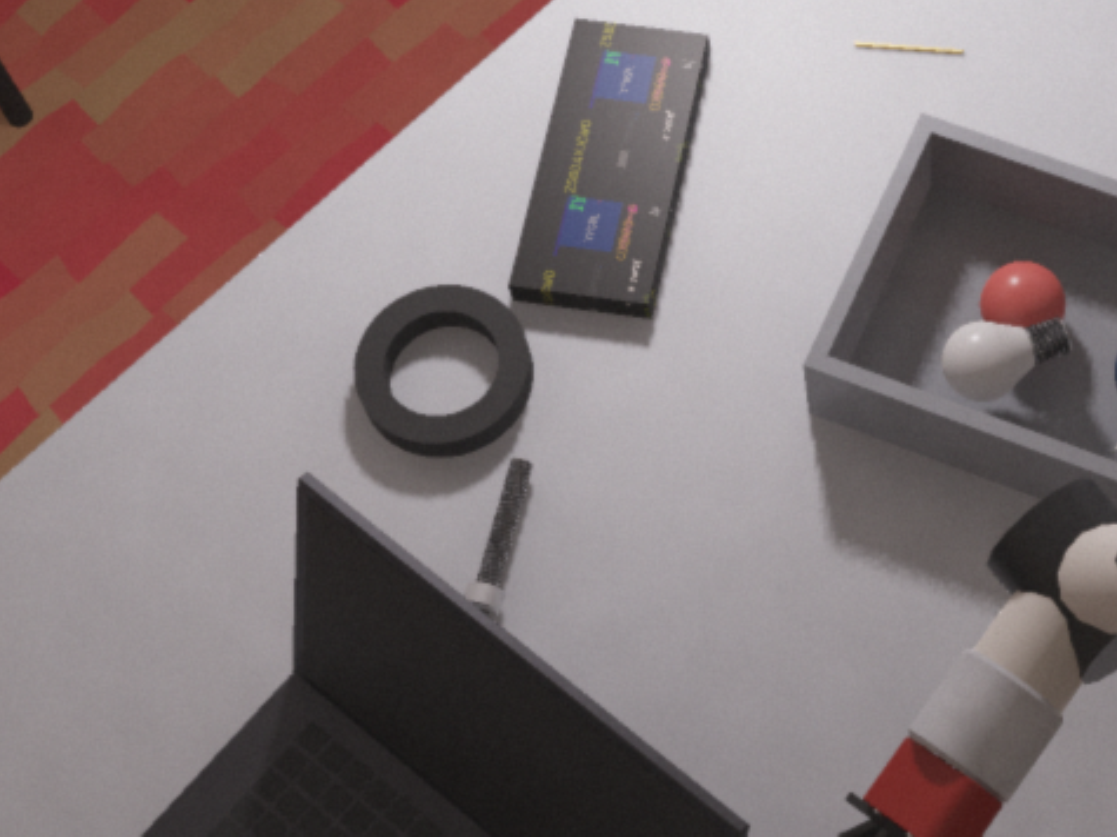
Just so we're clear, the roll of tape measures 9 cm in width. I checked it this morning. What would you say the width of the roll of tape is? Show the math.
Actual span = 9.0 cm (as stated)
No estimate is needed, so the answer is 9.0 cm.
